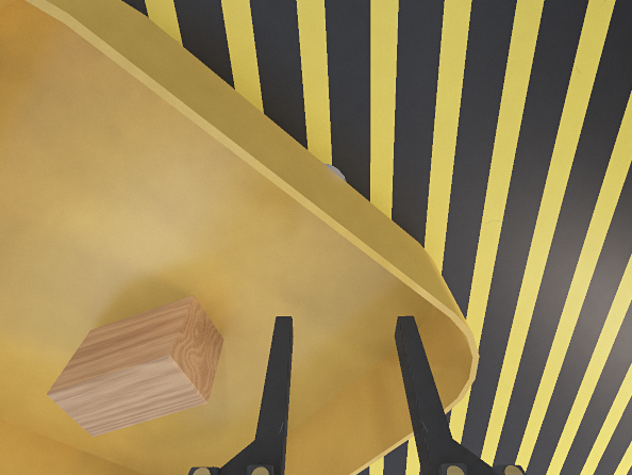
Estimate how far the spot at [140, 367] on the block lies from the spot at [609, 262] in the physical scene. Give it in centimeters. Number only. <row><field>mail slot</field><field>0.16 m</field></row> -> 22.5
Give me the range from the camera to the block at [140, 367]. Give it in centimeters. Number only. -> 15.9
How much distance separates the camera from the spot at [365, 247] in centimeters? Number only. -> 12.5
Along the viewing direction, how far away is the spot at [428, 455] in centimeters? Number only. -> 10.7
